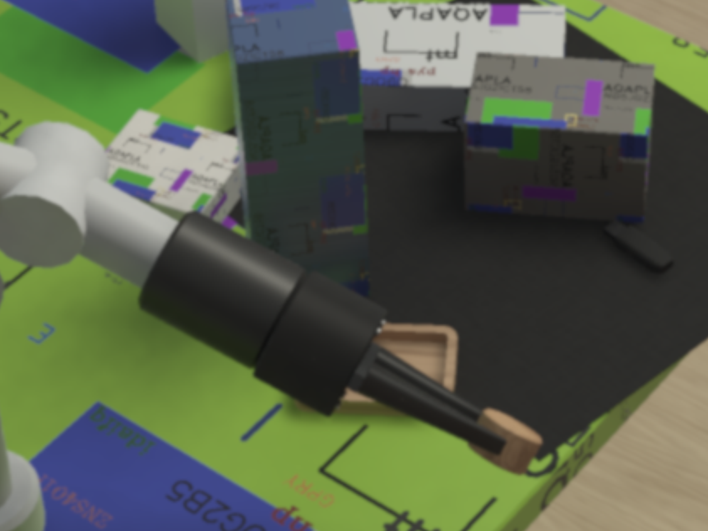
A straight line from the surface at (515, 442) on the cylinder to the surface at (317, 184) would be 0.9 ft long.
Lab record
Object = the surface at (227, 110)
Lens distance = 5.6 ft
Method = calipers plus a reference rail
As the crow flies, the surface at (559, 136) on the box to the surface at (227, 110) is 0.8 ft.
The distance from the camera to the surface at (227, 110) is 5.6 ft.
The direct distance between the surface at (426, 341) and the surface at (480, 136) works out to 0.5 ft.
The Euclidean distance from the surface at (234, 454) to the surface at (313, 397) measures 0.7 ft.
